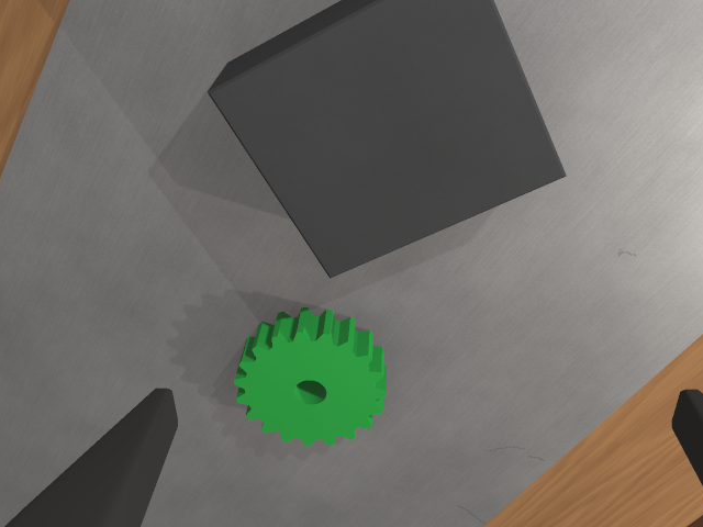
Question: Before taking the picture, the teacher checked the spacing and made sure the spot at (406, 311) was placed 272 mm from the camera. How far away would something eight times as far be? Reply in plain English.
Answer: That would be 2176 mm.

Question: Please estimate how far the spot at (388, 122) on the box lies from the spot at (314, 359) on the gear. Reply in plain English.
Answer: The segment joining the spot at (388, 122) on the box and the spot at (314, 359) on the gear has a length of 105 mm.

